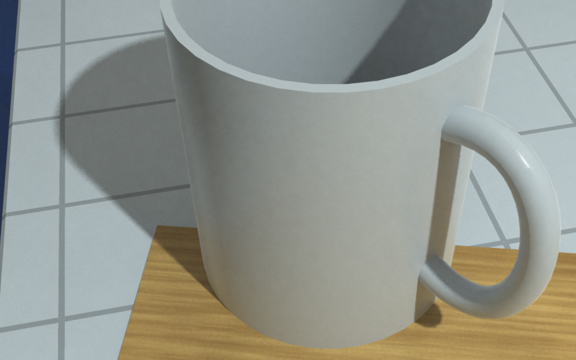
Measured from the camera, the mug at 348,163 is 196 mm away.
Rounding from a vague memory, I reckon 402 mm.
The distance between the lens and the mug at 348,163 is 196 mm.
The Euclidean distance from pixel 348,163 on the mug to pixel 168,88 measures 177 mm.
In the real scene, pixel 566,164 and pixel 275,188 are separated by 159 mm, point to point.
